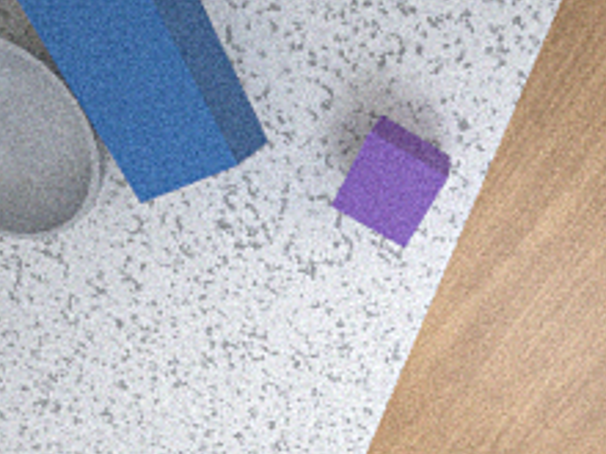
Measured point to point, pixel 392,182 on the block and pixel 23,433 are 28.9 cm apart.
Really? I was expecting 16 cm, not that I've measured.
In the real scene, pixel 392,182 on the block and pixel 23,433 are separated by 28.9 cm, point to point.
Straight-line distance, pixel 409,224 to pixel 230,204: 9.7 cm.
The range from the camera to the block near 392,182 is 26.1 cm.
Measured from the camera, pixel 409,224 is 26.5 cm away.
